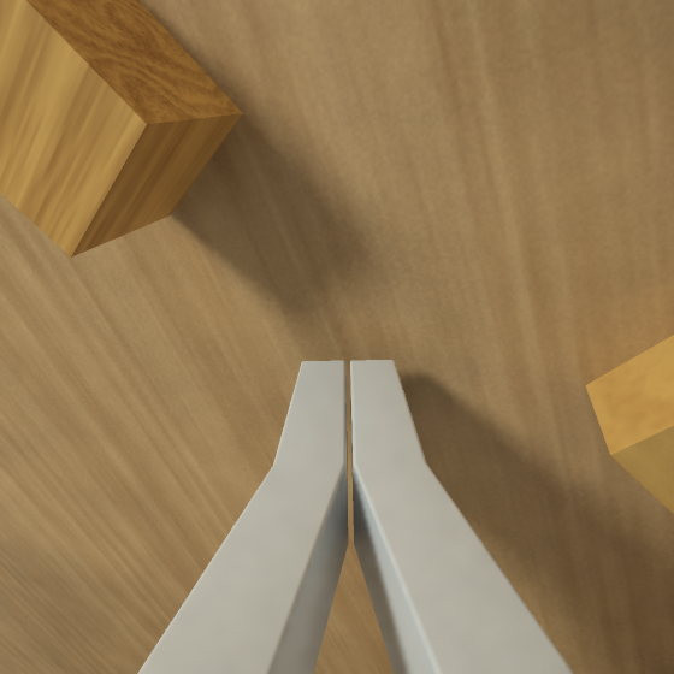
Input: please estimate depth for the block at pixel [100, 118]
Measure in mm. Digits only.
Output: 55
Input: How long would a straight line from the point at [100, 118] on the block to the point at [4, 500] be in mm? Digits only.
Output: 177
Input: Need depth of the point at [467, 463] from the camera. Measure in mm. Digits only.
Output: 99
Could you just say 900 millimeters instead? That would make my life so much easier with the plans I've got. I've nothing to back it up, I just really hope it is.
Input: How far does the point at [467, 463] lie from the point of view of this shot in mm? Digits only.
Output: 99
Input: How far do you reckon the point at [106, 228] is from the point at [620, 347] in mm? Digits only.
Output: 88
